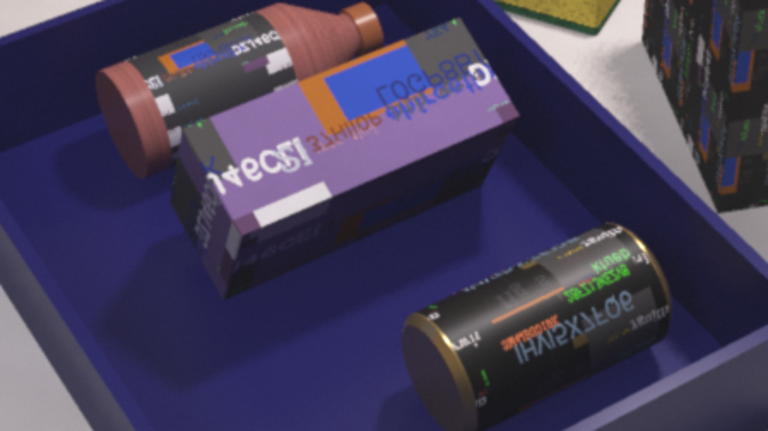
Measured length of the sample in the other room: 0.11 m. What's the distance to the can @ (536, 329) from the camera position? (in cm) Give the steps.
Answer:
True span: about 13.3 cm
Endpoints: (415, 389), (658, 267)
Span in the image = sqrt((658 - 415)^2 + (389 - 267)^2) = 272 px
Focal length: about 1840 px
Depth = focal length * true span / span in the image = 1840 * 13.3 / 272 = 90.0 cm
